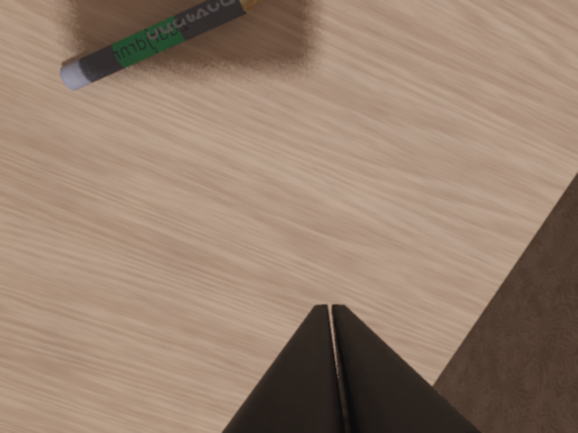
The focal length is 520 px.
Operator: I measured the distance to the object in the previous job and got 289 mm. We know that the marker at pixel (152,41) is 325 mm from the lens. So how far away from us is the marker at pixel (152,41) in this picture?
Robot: 325 mm
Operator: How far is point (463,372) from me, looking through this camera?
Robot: Roughly 893 mm
